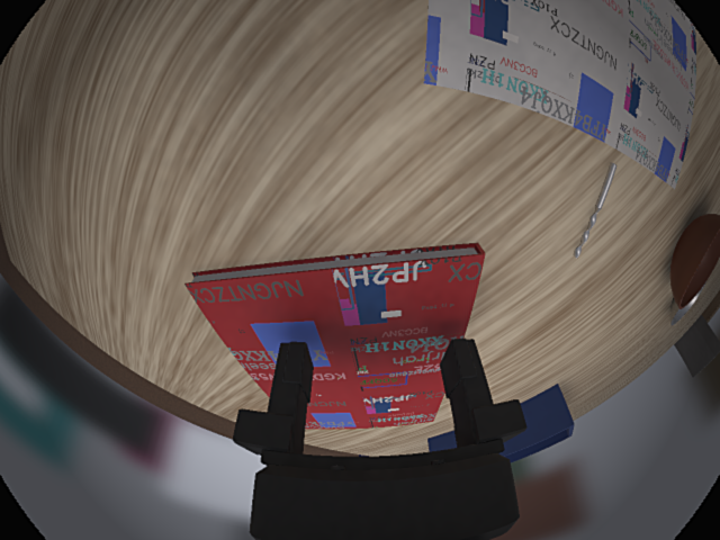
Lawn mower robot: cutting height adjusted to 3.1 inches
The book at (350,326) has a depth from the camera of 5 inches.
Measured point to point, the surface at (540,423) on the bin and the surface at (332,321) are 11.6 inches apart.
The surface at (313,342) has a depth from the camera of 5.4 inches.
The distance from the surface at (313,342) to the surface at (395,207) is 3.3 inches.
